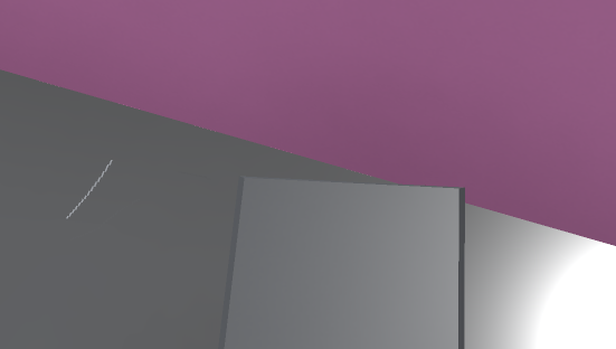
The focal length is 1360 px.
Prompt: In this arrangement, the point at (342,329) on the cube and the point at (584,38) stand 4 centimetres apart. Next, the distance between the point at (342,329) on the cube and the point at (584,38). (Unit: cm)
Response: 4 centimetres

